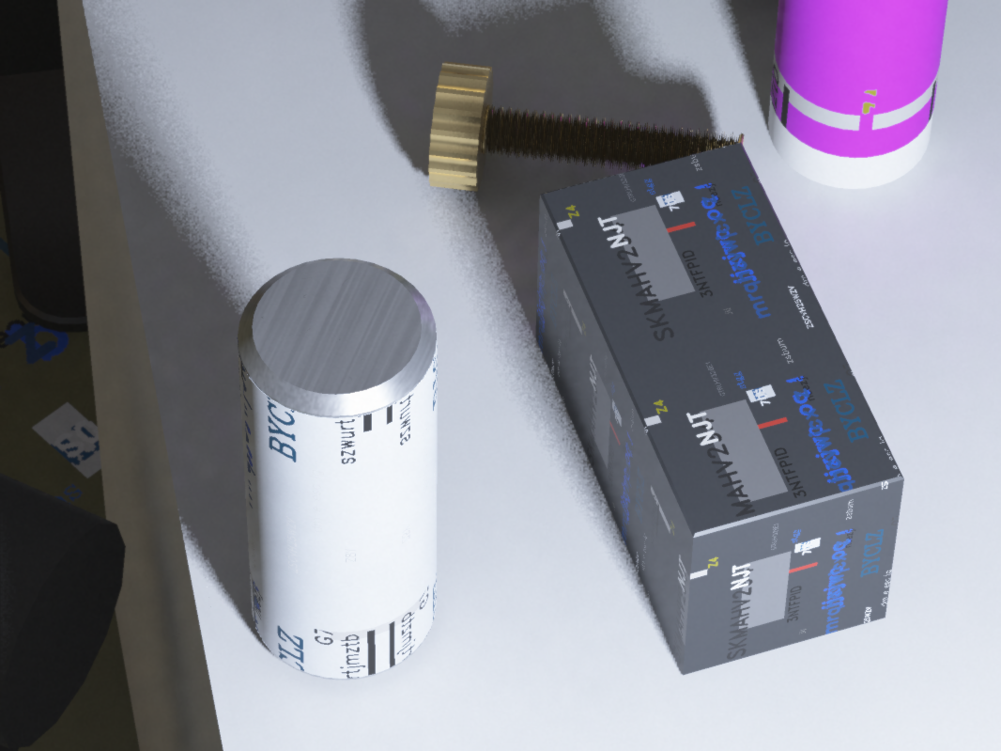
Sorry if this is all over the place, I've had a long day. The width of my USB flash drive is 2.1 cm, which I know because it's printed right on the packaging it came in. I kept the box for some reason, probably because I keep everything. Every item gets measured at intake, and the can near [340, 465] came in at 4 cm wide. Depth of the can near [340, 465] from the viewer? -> roughly 97 cm
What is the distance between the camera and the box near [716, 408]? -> roughly 102 cm
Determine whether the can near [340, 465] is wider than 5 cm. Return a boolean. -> false
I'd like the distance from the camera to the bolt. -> roughly 111 cm
